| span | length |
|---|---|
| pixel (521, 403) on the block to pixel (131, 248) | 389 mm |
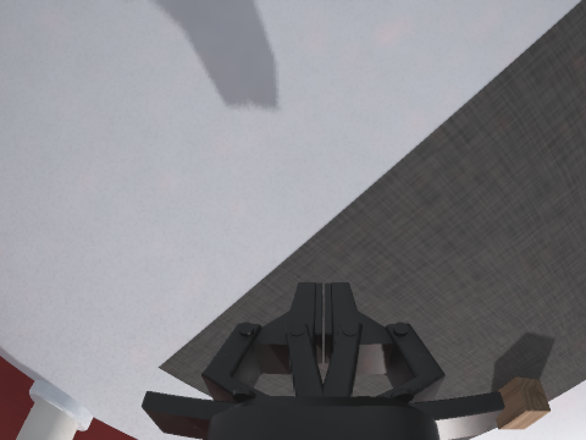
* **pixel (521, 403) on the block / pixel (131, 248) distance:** 389 mm
